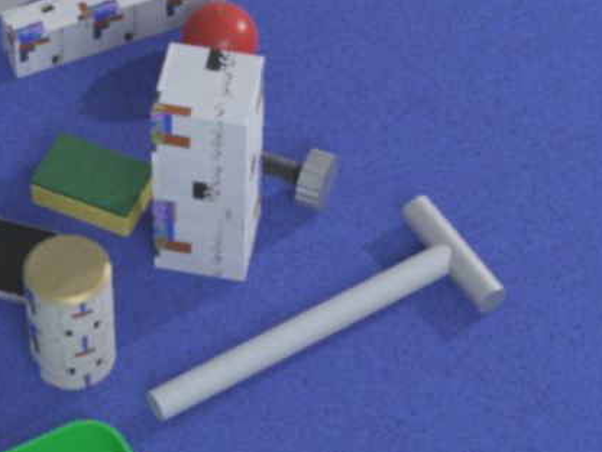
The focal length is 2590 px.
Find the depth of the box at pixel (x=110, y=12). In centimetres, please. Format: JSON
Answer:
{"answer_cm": 220}
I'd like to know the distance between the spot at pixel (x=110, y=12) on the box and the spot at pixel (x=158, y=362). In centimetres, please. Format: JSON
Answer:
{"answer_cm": 33}
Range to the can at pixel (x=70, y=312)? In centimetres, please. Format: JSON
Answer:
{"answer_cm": 194}
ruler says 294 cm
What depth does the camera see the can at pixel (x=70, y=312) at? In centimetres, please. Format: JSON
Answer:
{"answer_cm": 294}
